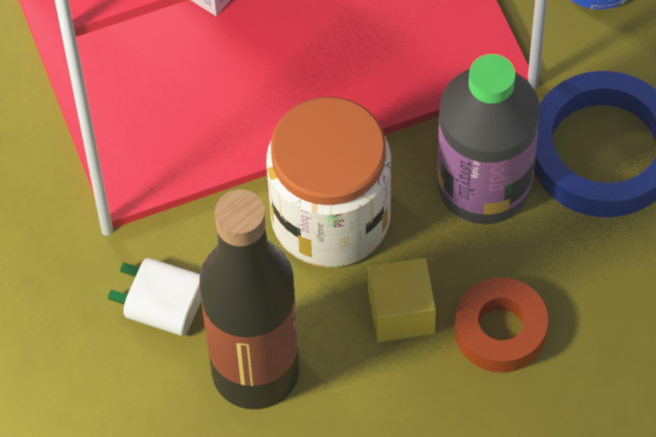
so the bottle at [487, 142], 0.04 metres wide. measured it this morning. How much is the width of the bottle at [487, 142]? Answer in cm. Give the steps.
Real size = 4.0 cm (given)
So the width is 4.0 cm.
